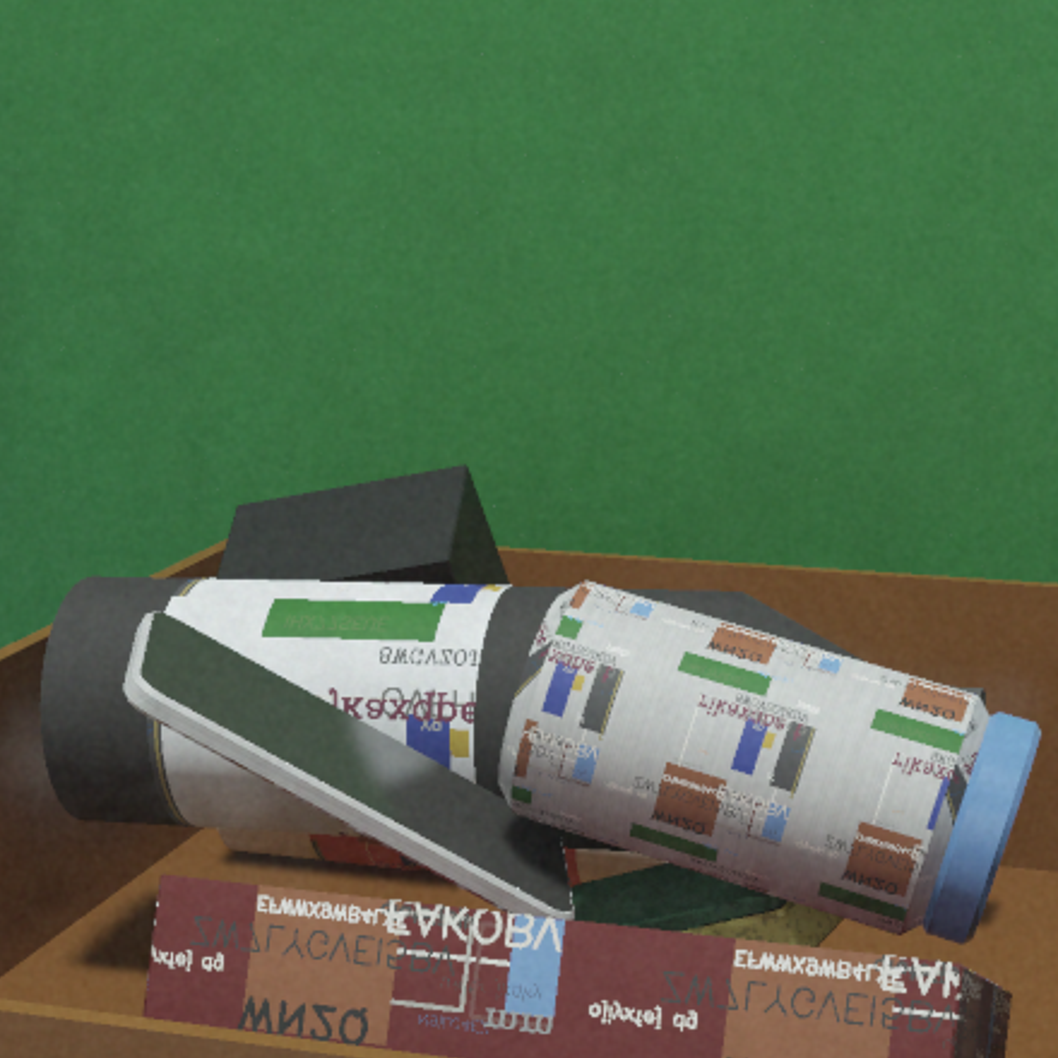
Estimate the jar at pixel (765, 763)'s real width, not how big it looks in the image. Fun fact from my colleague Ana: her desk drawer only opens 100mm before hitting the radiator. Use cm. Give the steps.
Distance: about 81.8 cm
Edges: (726, 878), (800, 644)
Apparent span = sqrt((800 - 726)^2 + (878 - 644)^2) = 245 px
Focal length: about 2800 px
True span = distance * apparent span / focal length = 81.8 * 245 / 2800 = 7.2 cm
